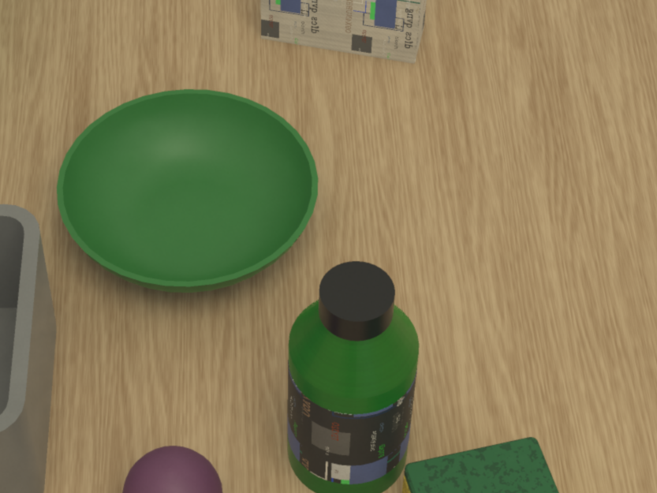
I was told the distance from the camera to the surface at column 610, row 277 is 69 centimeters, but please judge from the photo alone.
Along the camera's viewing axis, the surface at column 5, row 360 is 75.9 centimeters out.
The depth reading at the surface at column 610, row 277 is 80.3 centimeters.
